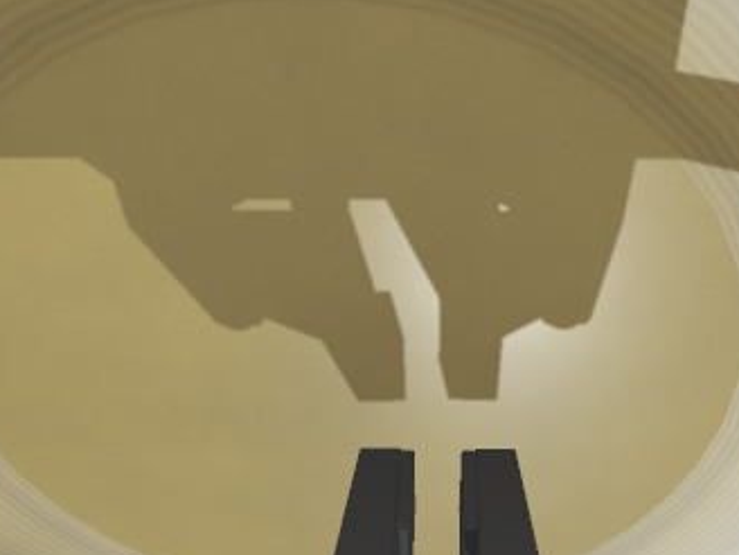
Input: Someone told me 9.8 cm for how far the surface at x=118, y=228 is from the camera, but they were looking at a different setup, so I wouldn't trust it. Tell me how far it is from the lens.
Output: Along the camera's viewing axis, the surface at x=118, y=228 is 10.8 cm out.
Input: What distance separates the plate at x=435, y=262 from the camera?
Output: Measured from the camera, the plate at x=435, y=262 is 10.7 cm away.
